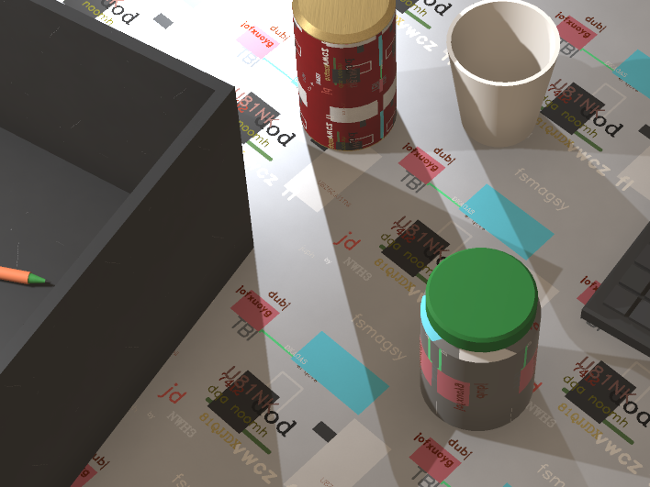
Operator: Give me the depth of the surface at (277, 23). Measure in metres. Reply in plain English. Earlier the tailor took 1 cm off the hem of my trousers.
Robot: Roughly 1.406 metres.
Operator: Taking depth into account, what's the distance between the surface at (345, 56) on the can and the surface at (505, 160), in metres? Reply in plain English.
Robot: 0.149 metres
